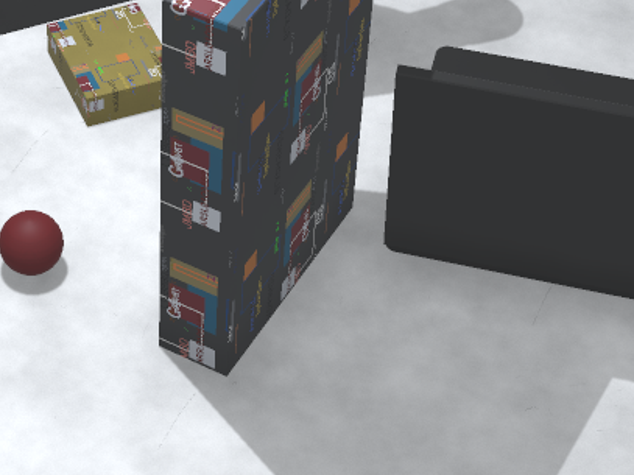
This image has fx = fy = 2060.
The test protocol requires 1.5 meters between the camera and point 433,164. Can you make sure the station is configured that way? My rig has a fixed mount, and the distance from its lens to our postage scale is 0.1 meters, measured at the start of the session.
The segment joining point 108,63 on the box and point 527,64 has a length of 0.3 meters.
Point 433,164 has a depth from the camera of 1.3 meters.
